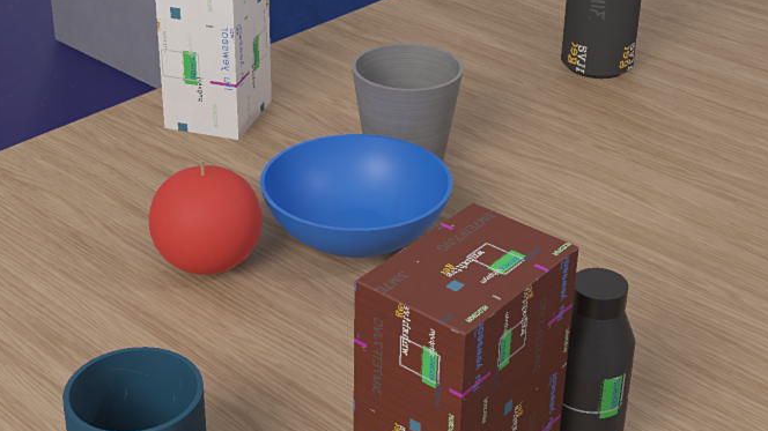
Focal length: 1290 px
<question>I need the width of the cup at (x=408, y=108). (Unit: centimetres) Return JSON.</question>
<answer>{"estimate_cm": 7.7}</answer>
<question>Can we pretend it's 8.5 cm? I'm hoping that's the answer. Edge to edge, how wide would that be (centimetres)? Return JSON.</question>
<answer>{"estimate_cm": 7.7}</answer>
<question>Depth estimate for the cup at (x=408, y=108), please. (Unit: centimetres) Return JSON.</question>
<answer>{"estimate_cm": 96.4}</answer>
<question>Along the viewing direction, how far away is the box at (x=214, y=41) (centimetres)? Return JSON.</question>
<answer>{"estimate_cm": 102.4}</answer>
